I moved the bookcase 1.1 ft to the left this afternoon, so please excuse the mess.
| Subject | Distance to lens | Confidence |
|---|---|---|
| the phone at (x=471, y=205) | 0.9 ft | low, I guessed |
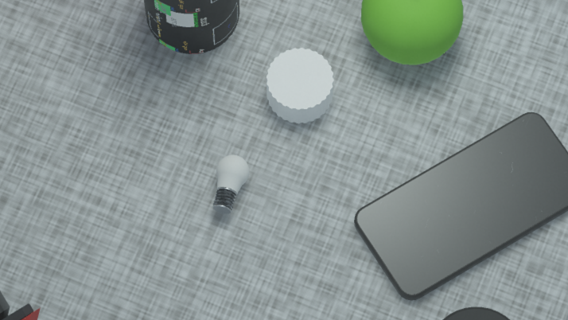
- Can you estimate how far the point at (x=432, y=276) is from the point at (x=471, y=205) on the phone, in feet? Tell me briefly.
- Close to 0.2 ft.
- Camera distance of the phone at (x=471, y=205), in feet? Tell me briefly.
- Around 4.8 ft.
